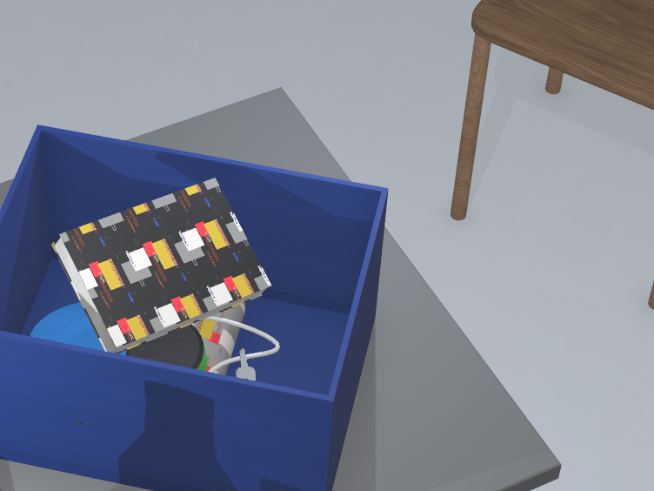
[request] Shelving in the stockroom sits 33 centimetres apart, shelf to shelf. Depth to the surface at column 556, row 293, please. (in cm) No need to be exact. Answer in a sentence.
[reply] The surface at column 556, row 293 sits 340 centimetres from the camera.
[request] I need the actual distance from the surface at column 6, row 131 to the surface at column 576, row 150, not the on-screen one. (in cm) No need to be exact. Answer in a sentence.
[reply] The segment joining the surface at column 6, row 131 and the surface at column 576, row 150 has a length of 104 centimetres.
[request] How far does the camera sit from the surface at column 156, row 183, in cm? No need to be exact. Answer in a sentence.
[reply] Relative to the camera, the surface at column 156, row 183 sits at a depth of 223 centimetres.
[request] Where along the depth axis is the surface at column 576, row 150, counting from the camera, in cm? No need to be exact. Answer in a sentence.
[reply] Relative to the camera, the surface at column 576, row 150 sits at a depth of 364 centimetres.
